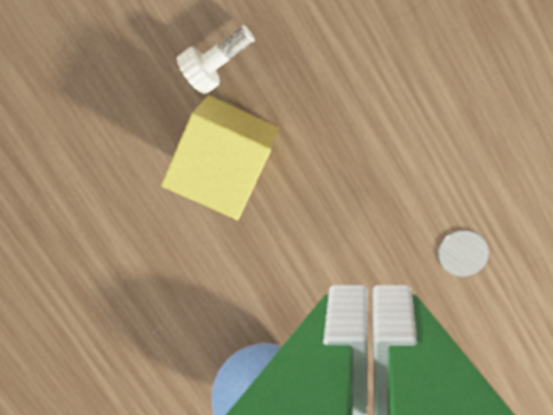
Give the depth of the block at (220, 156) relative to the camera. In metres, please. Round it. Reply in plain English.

The block at (220, 156) has a depth from the camera of 0.32 m.

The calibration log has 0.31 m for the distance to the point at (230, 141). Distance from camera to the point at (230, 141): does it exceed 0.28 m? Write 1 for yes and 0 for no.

1

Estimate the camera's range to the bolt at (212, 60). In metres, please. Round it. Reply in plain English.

The distance from the camera to the bolt at (212, 60) is 0.32 m.

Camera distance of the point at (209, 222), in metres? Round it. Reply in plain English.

Relative to the camera, the point at (209, 222) sits at a depth of 0.36 m.

